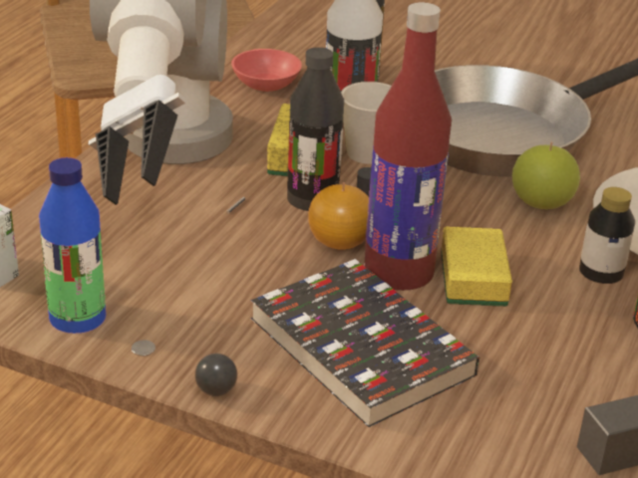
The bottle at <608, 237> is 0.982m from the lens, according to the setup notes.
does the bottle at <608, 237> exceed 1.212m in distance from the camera no
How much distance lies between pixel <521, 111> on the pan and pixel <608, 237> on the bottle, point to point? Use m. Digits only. 0.294
